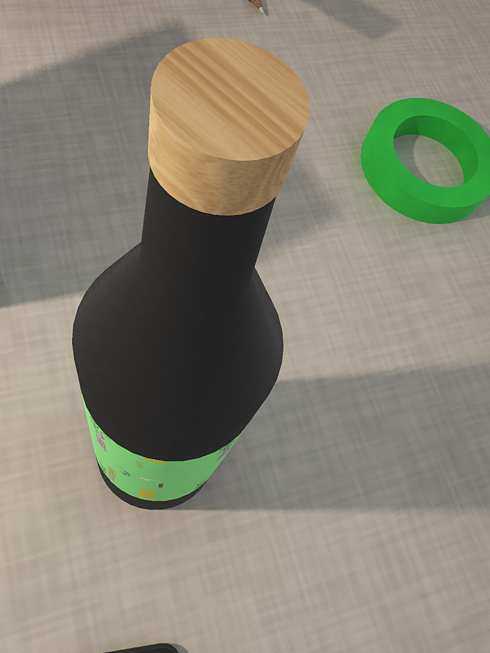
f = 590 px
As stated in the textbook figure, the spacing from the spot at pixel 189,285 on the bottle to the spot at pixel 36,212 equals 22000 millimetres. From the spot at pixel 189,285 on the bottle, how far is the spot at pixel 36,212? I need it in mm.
That 22000 millimetres doesn't fit this picture. I'd estimate 328 millimetres.

